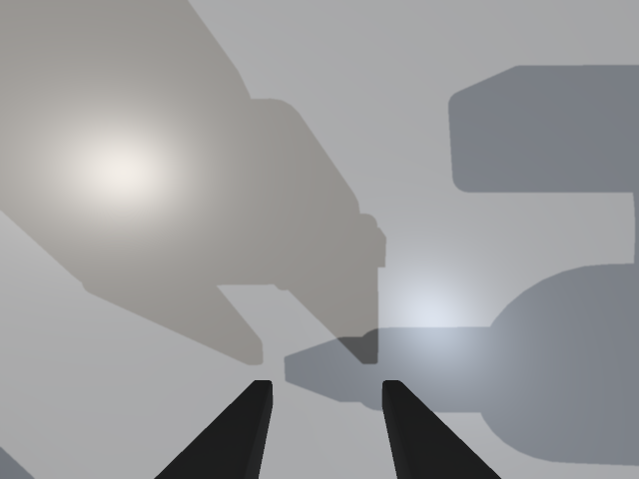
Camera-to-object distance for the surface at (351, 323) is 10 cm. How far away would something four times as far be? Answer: 40 cm
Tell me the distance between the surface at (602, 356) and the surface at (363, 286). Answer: 7.6 cm
